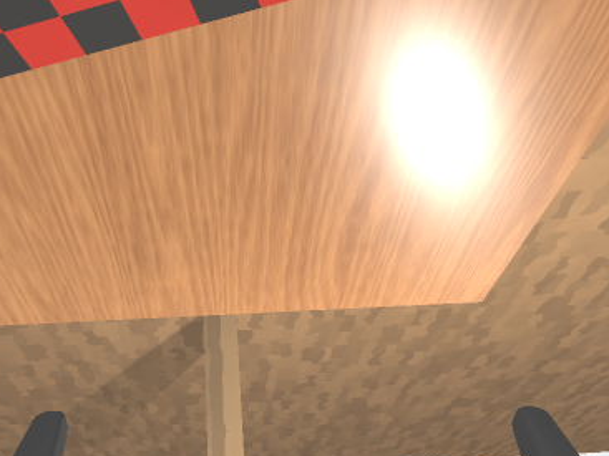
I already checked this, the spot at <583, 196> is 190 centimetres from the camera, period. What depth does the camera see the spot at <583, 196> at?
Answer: 190 centimetres.
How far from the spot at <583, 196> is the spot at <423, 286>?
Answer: 128.6 centimetres.
